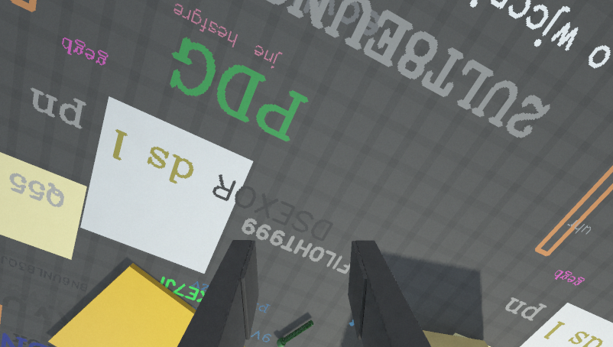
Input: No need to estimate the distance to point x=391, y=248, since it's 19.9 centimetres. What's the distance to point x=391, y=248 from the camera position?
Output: 19.9 centimetres
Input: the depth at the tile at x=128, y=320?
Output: 21.7 centimetres
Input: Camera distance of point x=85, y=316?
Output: 21.6 centimetres
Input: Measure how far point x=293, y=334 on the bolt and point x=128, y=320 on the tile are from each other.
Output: 13.9 centimetres
